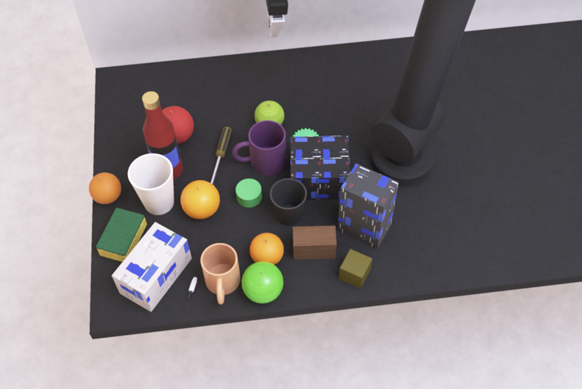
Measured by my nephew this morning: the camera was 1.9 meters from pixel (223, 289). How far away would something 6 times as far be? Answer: 11.4 meters.
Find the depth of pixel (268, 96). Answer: About 2.27 meters.
